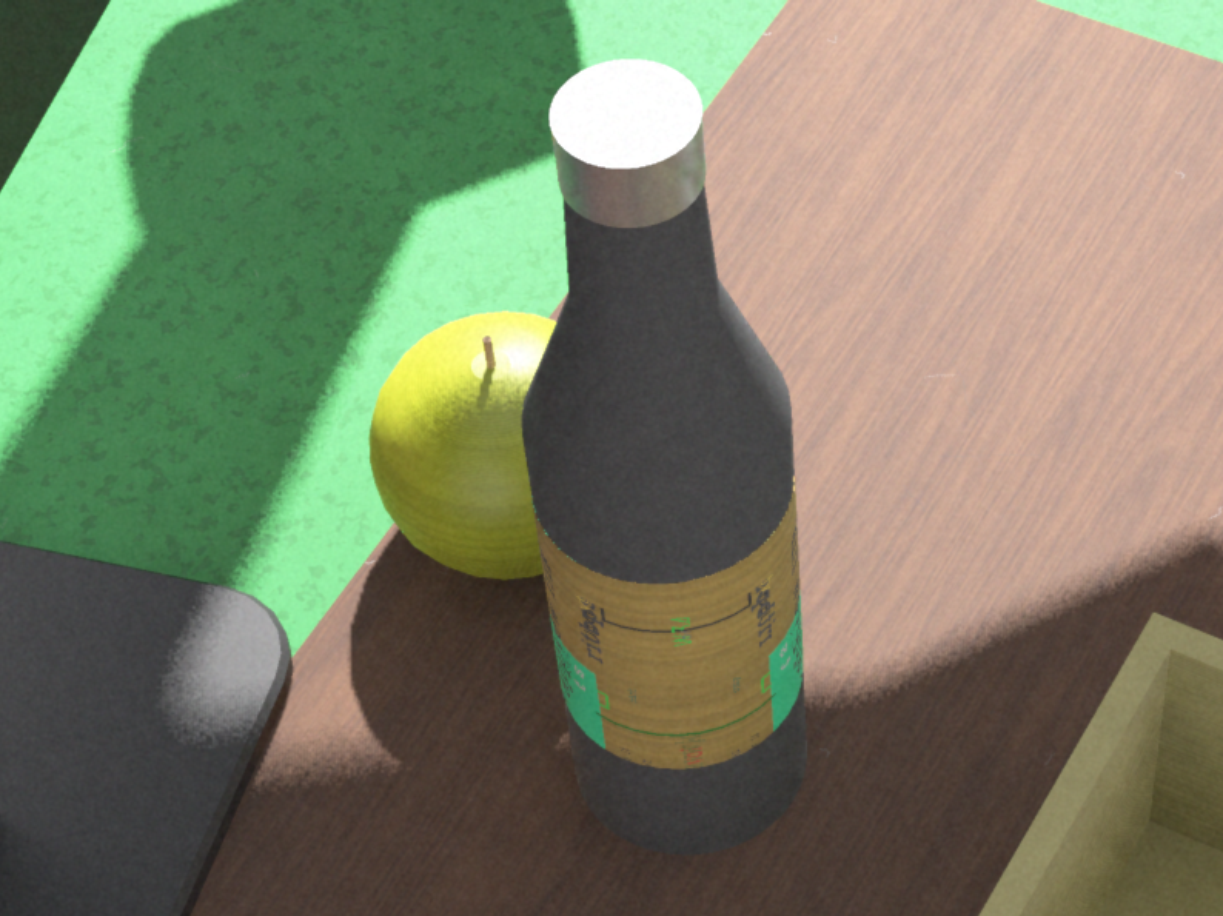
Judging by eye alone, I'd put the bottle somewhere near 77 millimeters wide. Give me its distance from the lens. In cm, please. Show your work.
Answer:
Real span ≈ 5.8 cm
Opposite edges: (527, 466), (791, 448)
Span in pixels = √((791 − 527)² + (466 − 448)²) = 265 px
Focal length ≈ 3040 px
Distance = focal length × real span ÷ span in pixels = 3040 × 5.8 ÷ 265 = 66.5 cm
